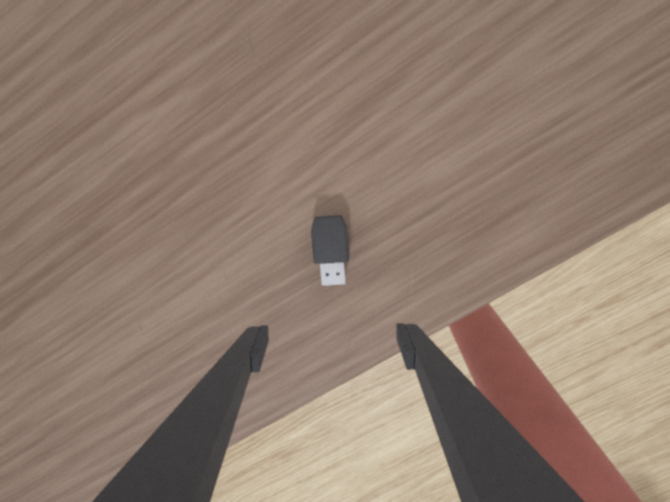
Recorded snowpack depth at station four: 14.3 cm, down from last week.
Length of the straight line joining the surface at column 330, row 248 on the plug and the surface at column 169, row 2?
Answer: approx. 13.8 cm
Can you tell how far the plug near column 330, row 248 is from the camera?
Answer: approx. 22.4 cm
